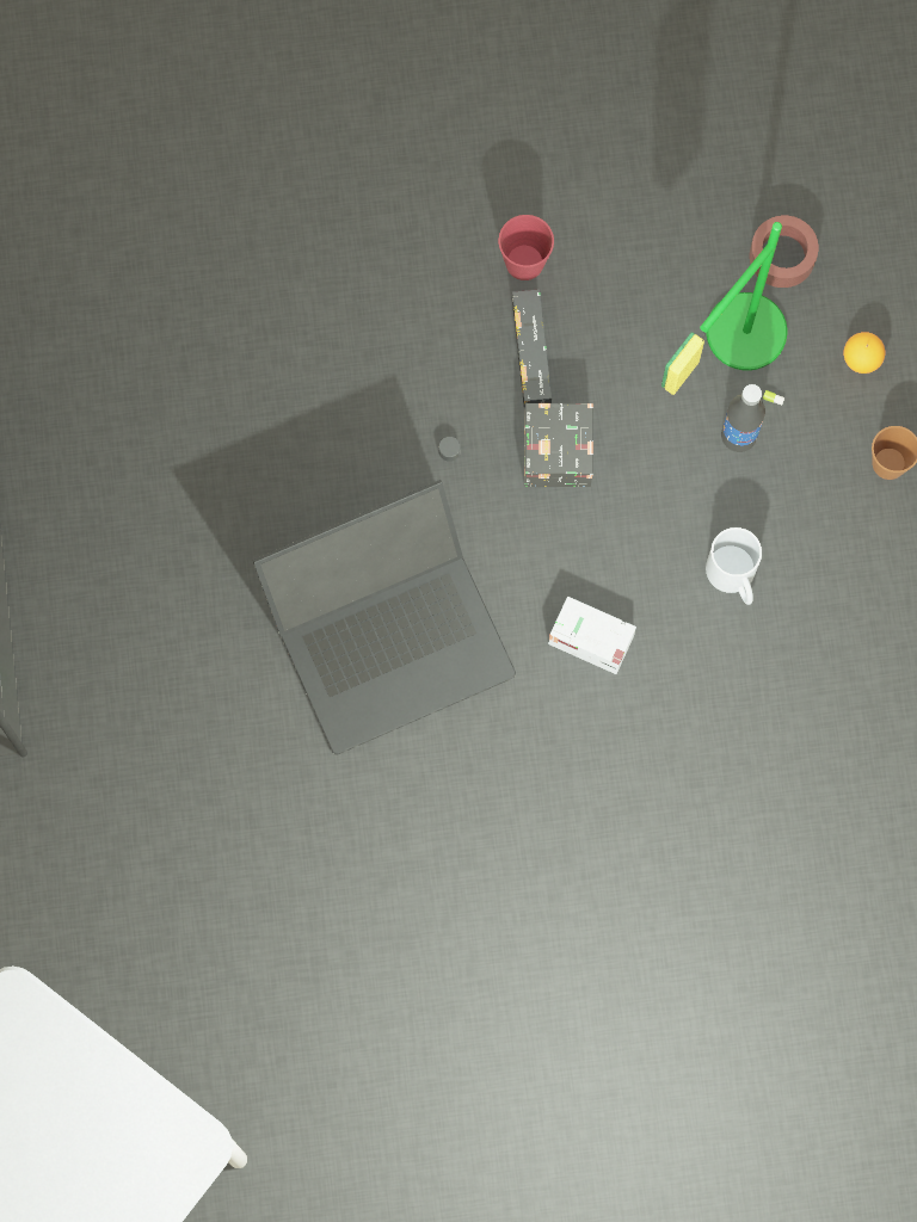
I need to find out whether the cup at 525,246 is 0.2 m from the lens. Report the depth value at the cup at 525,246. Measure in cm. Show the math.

Real span ≈ 8.8 cm
Edges: (499, 247), (552, 247)
Apparent span = 552 - 499 = 53 px
Focal length ≈ 3180 px
Depth = focal length × real span / apparent span = 3180 × 8.8 / 53 = 528.0 cm
